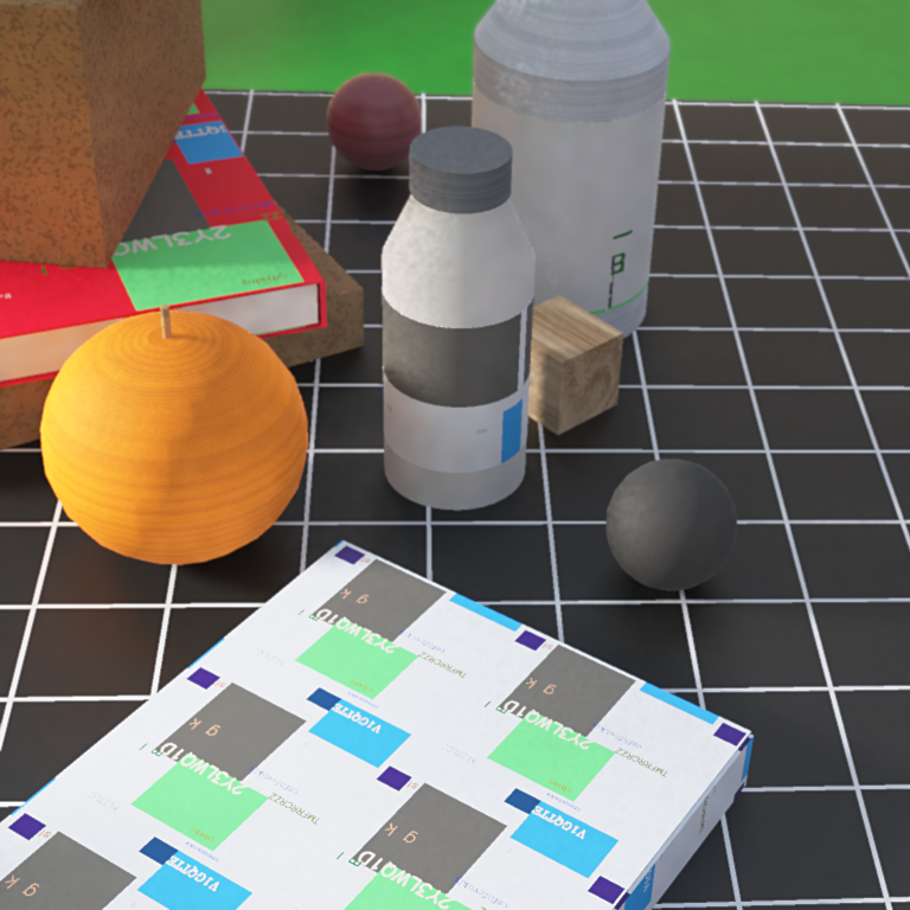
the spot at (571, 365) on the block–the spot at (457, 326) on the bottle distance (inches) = 2.9
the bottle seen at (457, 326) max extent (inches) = 4.8
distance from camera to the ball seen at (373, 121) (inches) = 28.5
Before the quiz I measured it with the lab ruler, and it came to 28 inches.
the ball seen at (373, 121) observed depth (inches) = 28
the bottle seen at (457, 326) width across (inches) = 1.7
